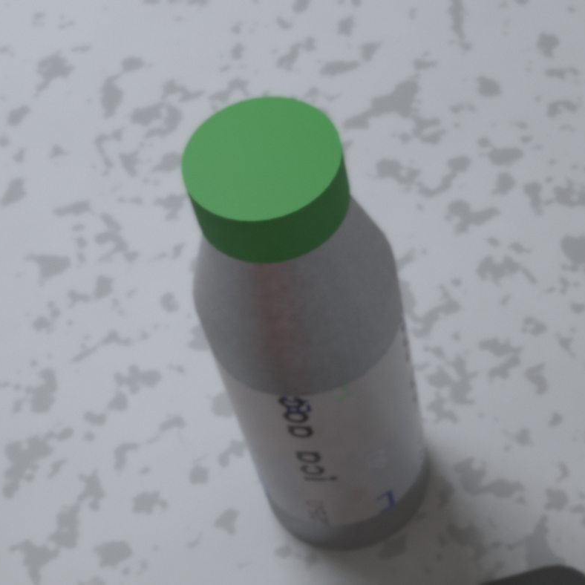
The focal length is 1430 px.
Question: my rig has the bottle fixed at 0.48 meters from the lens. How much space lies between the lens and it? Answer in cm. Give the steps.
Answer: Distance ≈ 48.0 cm, as given
Answer: 48.0 cm
